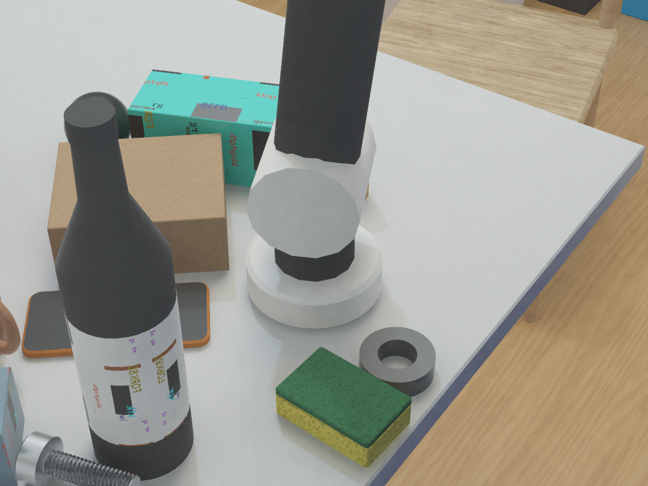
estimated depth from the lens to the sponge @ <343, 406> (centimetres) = 84.6
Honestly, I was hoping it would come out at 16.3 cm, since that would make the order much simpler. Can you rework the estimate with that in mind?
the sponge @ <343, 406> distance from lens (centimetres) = 84.6
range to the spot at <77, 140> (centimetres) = 66
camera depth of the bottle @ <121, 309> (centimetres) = 71.7
